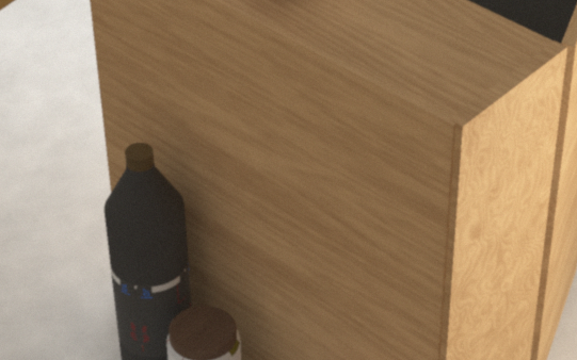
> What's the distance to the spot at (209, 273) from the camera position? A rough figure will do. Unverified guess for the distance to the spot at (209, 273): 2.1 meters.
2 meters.
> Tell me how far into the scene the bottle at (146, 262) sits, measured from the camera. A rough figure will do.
1.9 meters.
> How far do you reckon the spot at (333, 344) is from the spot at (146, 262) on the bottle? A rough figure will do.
0.2 meters.
